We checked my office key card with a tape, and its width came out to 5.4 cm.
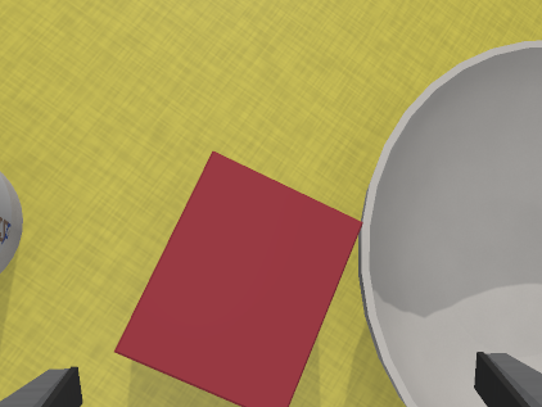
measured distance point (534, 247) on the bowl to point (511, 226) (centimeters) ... 1.5
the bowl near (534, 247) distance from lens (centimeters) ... 25.1
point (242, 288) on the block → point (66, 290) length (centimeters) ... 9.2
